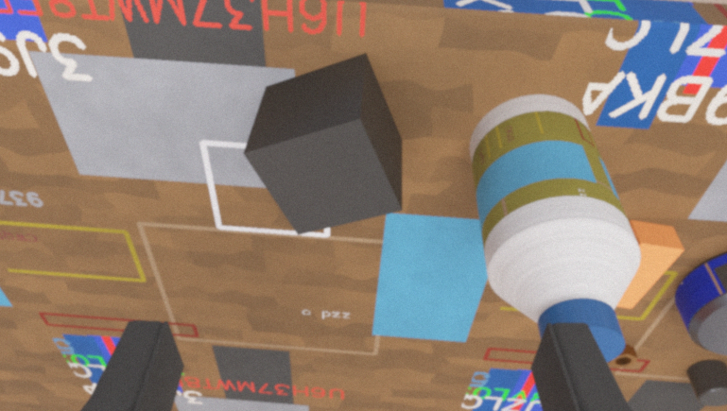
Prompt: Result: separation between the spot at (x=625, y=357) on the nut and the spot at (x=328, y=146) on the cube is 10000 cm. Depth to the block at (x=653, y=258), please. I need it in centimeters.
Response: 33.4 cm

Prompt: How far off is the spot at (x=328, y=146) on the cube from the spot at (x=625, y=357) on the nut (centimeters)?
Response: I think there's been a mix-up: it looks like 34.1 cm, not 10000 cm.

